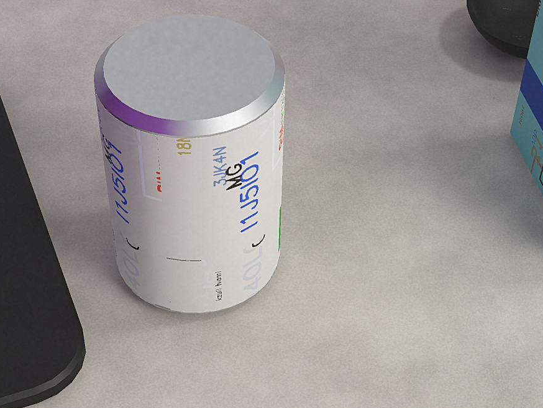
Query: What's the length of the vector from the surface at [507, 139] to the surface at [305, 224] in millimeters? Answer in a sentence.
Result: It's about 123 millimeters.
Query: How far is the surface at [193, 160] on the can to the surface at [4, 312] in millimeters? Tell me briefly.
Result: 118 millimeters or so.
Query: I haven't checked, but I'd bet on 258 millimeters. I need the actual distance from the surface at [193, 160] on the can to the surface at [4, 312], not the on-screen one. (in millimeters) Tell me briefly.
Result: About 118 millimeters.
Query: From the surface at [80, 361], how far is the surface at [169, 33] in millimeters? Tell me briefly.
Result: 138 millimeters or so.
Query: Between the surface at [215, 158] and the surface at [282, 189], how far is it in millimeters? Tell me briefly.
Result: Just about 126 millimeters.
